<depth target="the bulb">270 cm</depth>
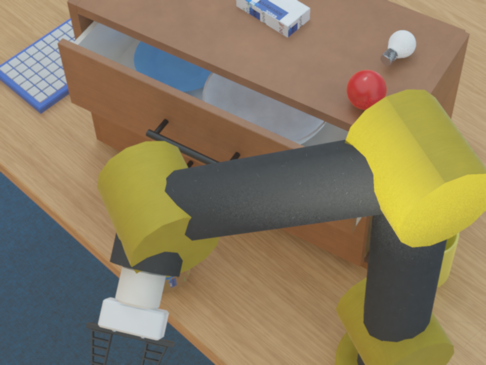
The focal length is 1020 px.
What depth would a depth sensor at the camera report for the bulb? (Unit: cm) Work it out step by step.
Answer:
Distance = 270.0 cm (as stated)
Answer: 270.0 cm
